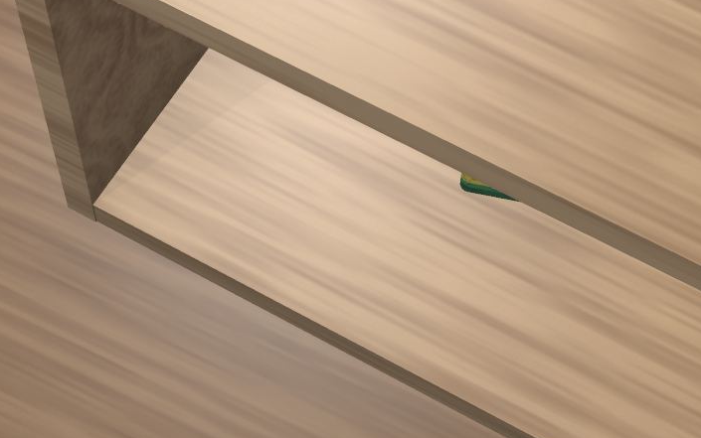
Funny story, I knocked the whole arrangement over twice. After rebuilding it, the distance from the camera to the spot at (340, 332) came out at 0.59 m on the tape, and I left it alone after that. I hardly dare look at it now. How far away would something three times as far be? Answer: 1.77 m
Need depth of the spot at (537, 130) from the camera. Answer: 0.459 m
